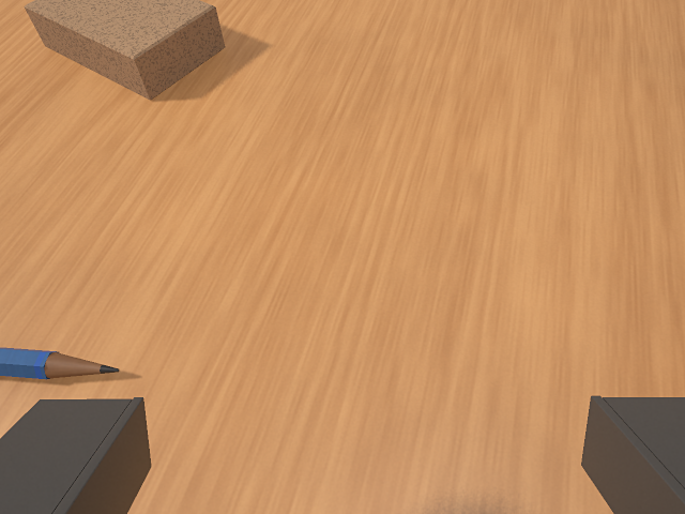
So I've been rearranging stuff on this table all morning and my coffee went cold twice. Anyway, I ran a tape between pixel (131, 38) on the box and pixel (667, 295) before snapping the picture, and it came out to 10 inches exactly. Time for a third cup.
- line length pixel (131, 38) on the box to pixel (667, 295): 10 inches
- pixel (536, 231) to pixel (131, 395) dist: 6 inches
